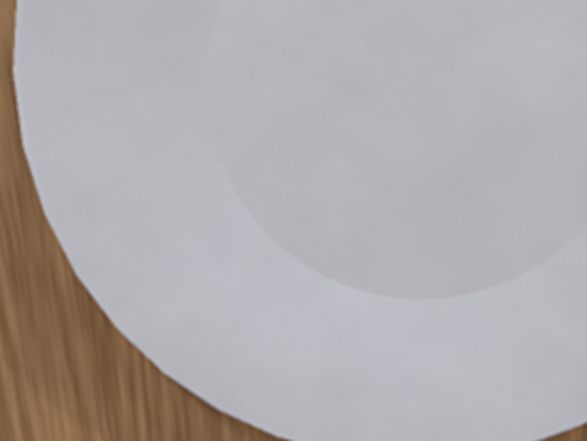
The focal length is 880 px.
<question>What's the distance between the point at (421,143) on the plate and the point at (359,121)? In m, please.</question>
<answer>around 0.023 m</answer>
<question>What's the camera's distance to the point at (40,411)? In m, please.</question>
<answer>around 0.34 m</answer>
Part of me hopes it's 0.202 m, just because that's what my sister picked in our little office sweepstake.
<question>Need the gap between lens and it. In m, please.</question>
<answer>around 0.34 m</answer>
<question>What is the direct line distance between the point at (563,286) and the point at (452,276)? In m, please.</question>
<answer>around 0.04 m</answer>
